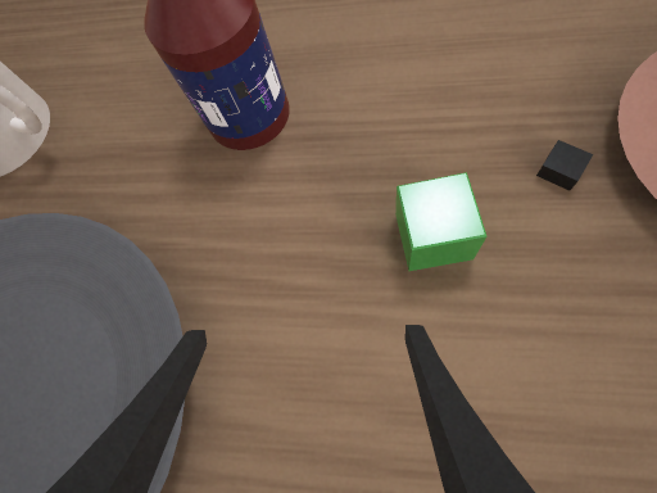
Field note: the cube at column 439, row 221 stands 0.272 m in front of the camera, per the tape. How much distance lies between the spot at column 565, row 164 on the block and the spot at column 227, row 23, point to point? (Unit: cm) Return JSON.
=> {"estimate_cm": 25.9}
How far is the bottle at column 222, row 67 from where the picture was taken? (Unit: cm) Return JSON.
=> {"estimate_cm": 28.5}
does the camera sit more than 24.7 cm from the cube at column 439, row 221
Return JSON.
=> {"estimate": true}
